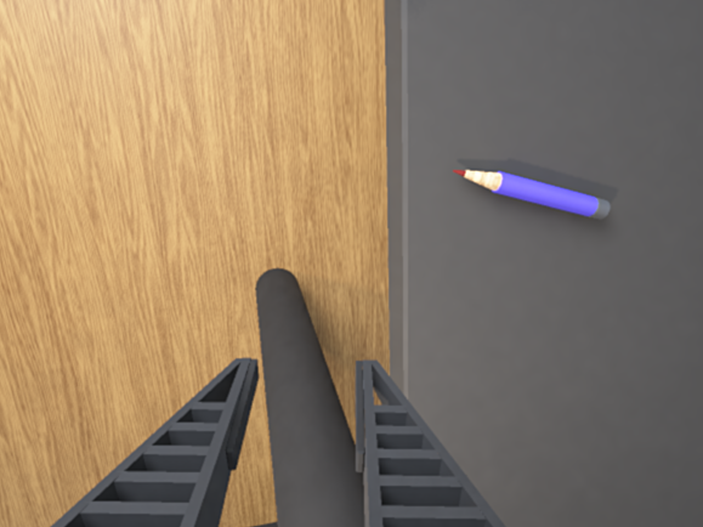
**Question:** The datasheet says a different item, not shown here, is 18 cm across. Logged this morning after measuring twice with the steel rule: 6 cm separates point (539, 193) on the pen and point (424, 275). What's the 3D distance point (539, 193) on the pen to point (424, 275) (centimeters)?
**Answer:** 6

